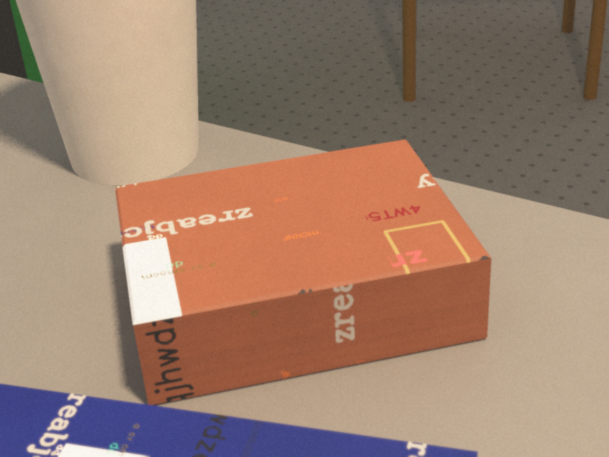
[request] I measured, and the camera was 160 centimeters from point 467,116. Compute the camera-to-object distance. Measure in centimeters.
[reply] 160
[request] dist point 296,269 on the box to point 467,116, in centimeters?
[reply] 143.7
